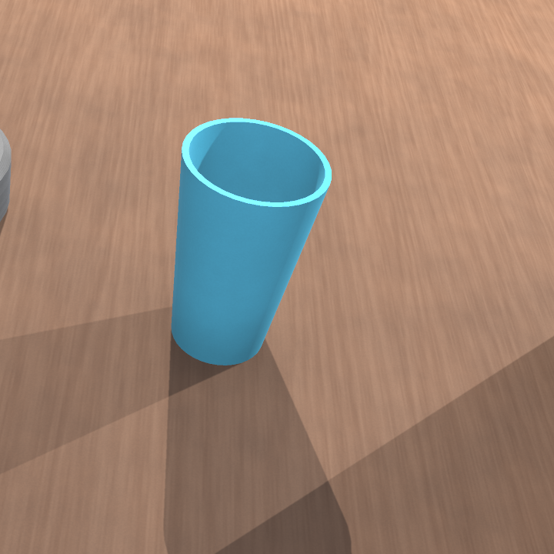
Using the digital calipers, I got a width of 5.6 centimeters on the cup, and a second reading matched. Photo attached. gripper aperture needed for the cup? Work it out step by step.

Actual size = 5.6 cm (given)
There's nothing to calculate: the width is 5.6 cm.
